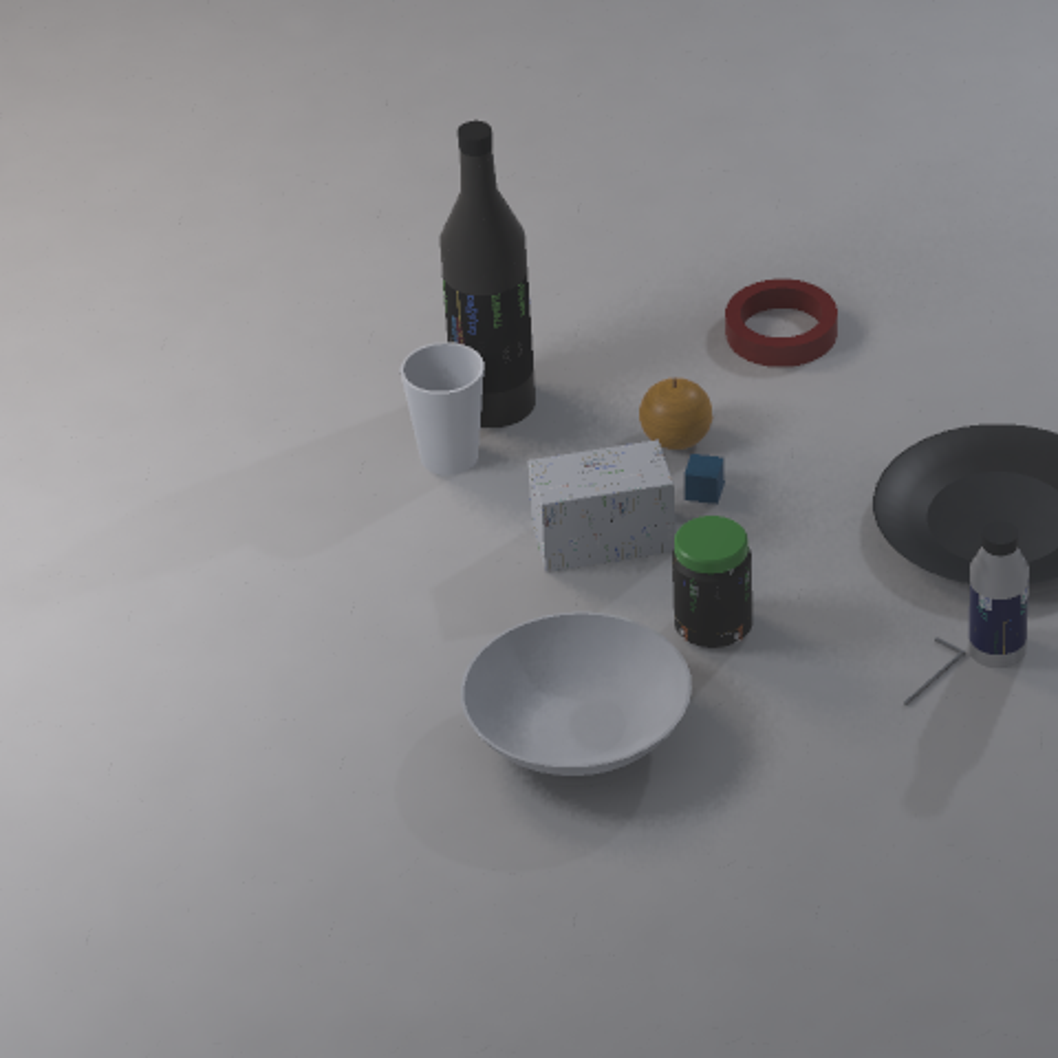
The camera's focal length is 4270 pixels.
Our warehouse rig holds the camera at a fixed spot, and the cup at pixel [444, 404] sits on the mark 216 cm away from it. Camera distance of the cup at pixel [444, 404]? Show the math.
Depth ≈ 216.0 cm, as given
Answer: 216.0 cm
